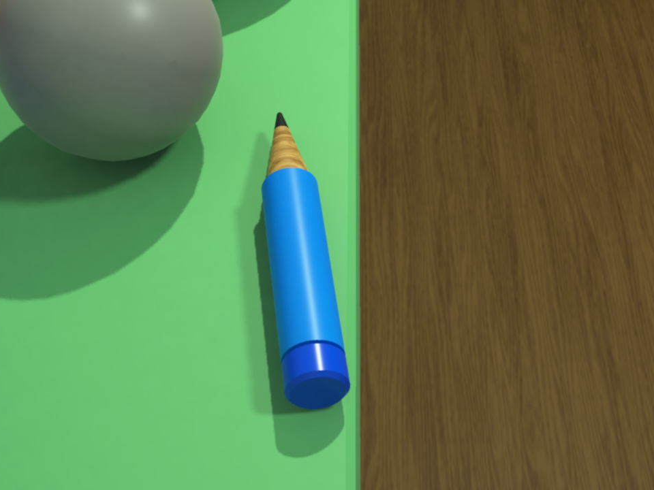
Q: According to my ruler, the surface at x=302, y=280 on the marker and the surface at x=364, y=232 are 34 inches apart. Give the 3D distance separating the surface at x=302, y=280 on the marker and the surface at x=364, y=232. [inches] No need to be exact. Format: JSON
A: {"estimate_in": 34}
